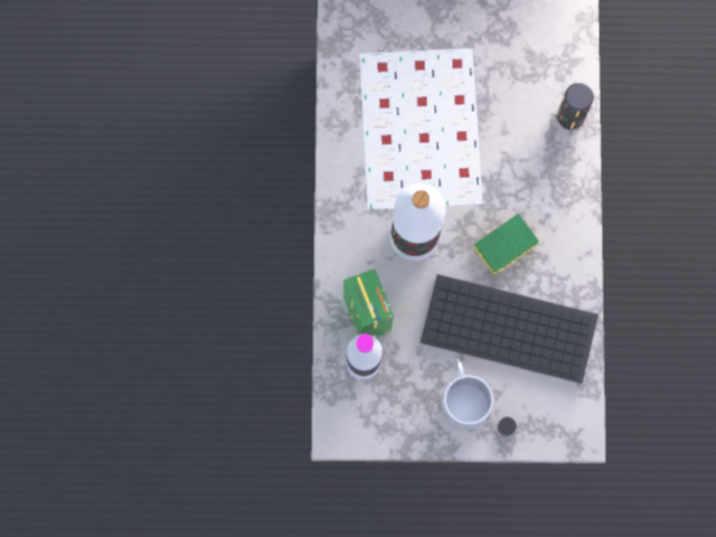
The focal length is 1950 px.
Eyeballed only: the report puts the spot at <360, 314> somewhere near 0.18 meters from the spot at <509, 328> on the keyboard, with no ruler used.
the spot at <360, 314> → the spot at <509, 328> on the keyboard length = 0.32 meters
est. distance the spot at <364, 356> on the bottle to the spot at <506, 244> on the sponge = 0.38 meters
